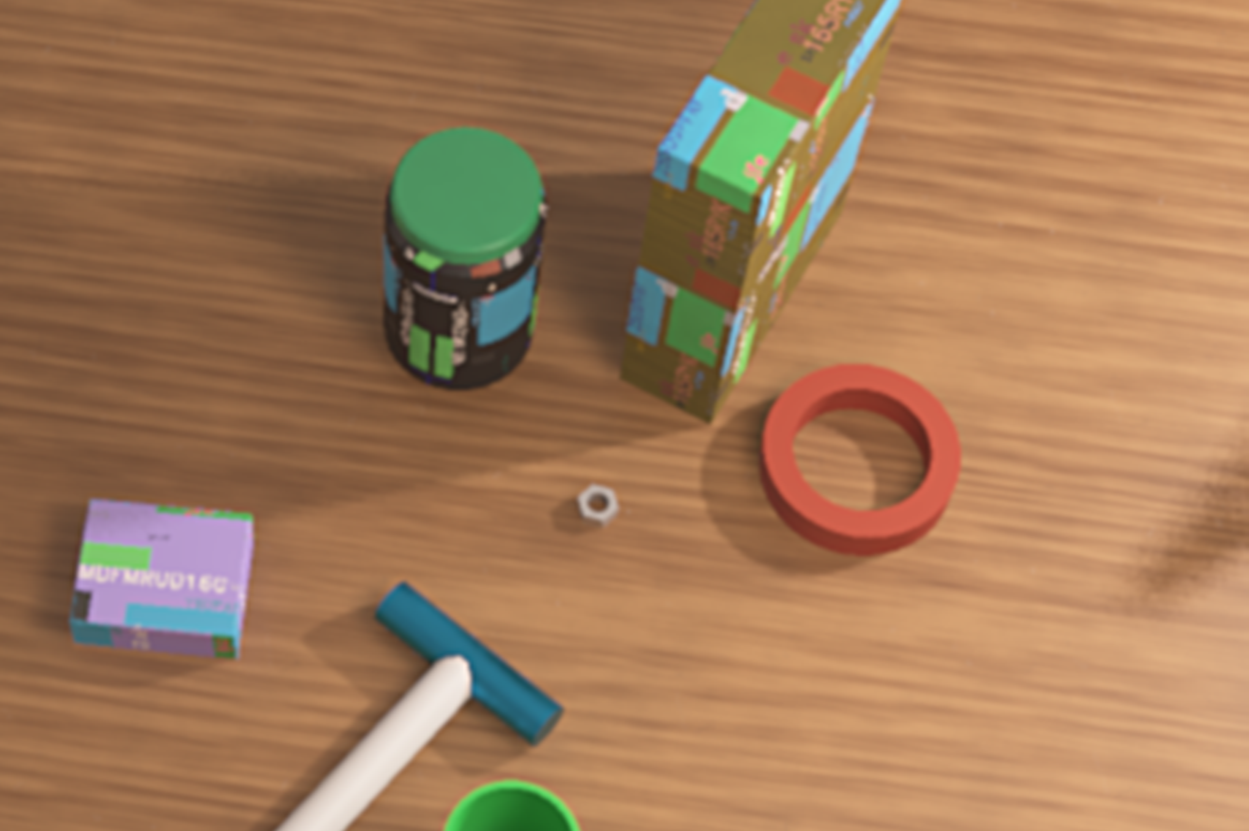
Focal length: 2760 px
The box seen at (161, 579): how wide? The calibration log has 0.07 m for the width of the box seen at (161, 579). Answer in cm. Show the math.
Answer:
Physical size ≈ 7.0 cm (given)
There's nothing to calculate: the width is 7.0 cm.
